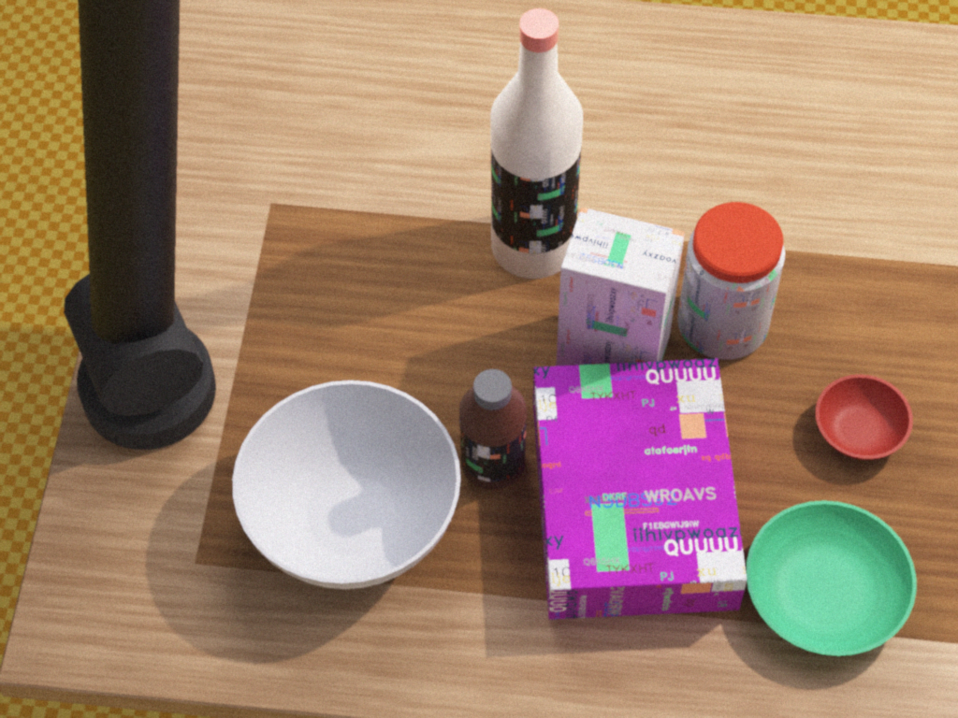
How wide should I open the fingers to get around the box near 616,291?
0.09 m
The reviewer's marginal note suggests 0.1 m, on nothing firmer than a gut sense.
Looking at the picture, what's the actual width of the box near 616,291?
0.09 m
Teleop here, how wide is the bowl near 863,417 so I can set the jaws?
0.08 m
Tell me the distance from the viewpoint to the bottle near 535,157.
1.59 m
